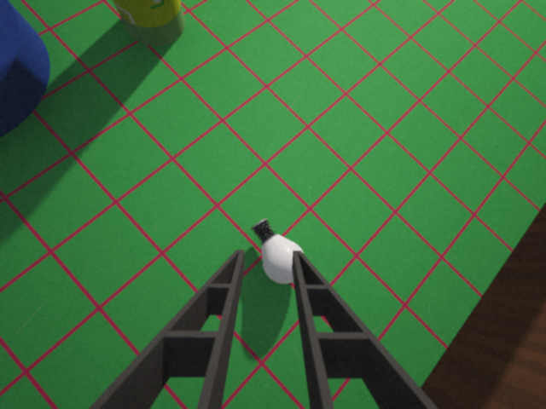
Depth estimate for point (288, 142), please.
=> Roughly 17.6 cm
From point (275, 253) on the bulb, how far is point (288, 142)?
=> Roughly 8.2 cm
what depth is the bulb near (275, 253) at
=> Roughly 13.6 cm
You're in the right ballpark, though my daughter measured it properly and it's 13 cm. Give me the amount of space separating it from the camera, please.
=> 13 cm
